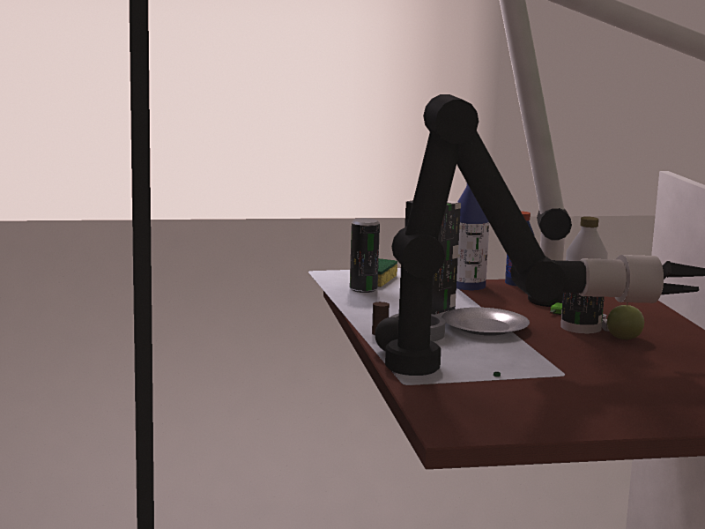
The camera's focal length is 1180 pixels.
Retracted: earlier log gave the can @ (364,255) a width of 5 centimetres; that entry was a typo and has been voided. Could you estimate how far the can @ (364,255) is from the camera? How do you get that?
True span ≈ 5.1 cm
Opposite edges: (351, 254), (378, 255)
Span in the image = sqrt((378 - 351)^2 + (255 - 254)^2) = 27 px
Distance from the camera = focal length * true span / span in the image = 1180 * 5.1 / 27 = 222.9 cm
